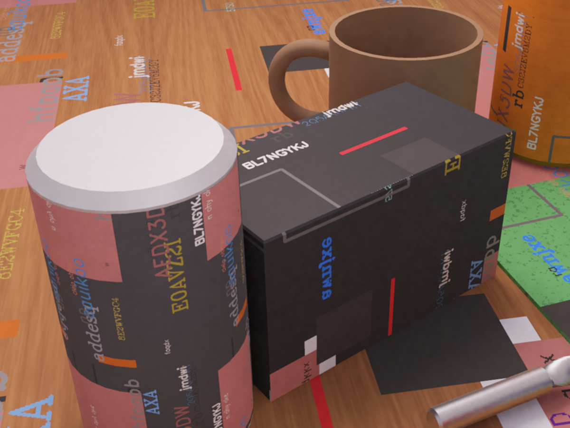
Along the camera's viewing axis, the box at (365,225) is 31.4 centimetres out.
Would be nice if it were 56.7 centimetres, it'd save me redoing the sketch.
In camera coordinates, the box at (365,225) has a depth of 31.4 centimetres.
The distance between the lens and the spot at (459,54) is 41.8 centimetres.
